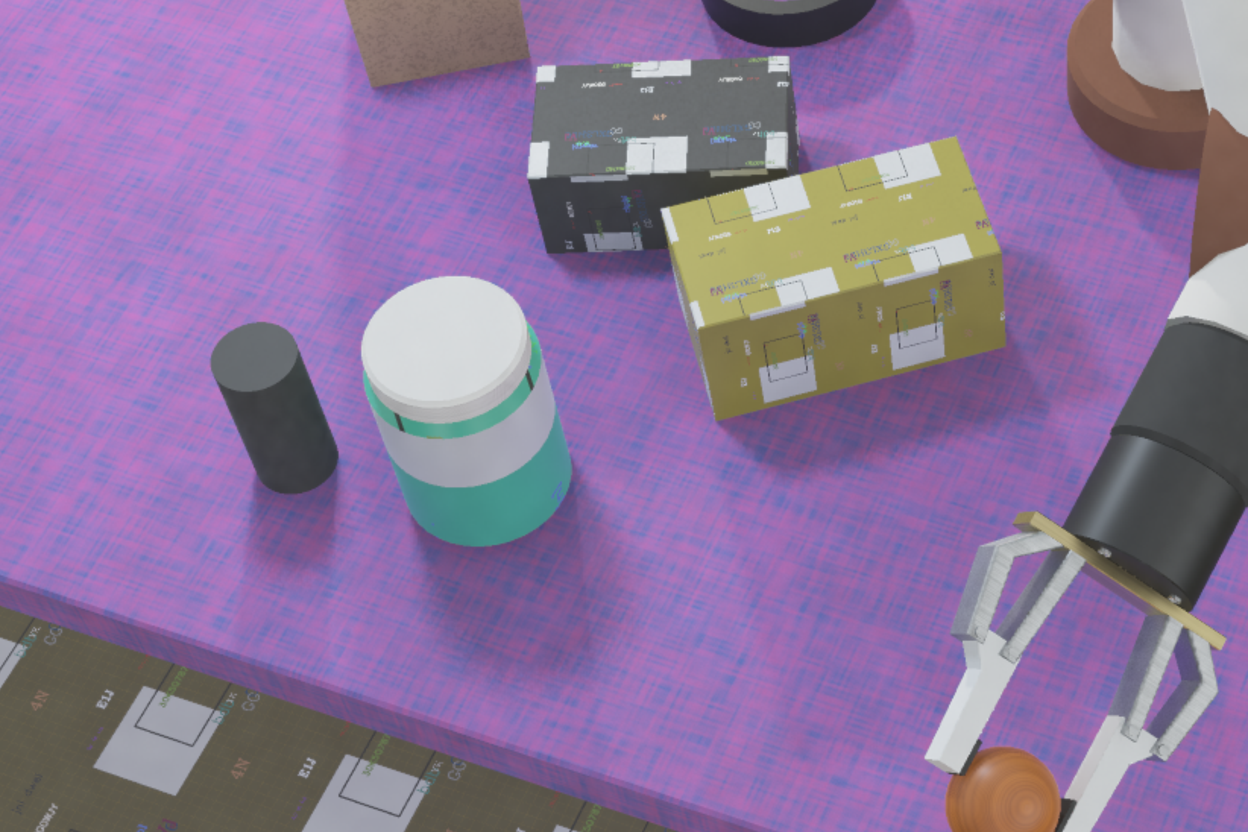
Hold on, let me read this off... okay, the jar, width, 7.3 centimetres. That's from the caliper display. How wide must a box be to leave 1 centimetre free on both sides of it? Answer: Going by the figure you gave, it's 9.3 centimetres.
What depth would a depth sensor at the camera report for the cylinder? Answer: The camera is 119.5 centimetres from the cylinder.
